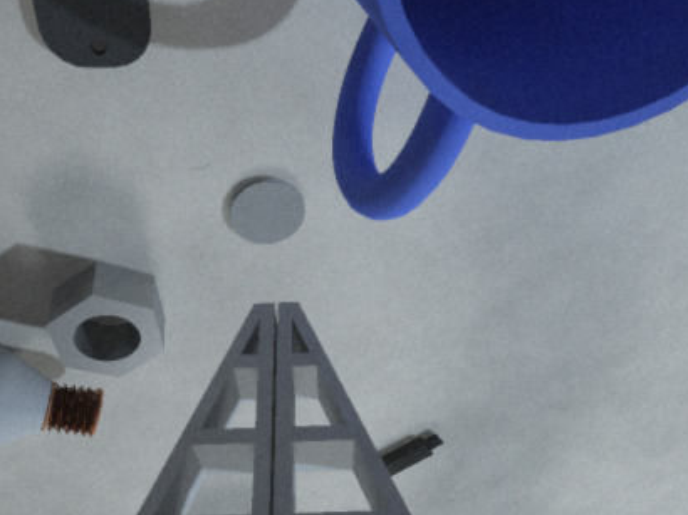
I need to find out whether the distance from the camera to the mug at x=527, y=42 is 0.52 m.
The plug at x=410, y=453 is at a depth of 0.291 m.
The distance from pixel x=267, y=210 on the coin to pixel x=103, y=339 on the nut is 0.071 m.
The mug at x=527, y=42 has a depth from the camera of 0.135 m.
